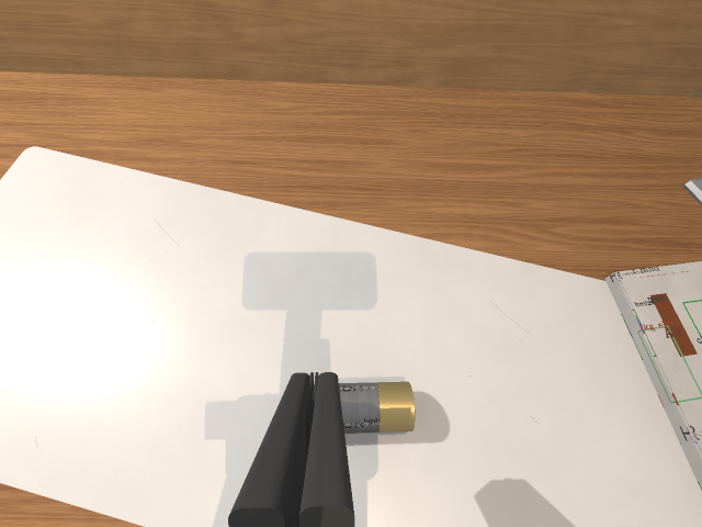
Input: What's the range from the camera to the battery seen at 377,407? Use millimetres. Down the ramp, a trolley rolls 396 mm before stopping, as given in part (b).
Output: 202
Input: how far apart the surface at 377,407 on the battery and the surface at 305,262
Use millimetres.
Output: 108
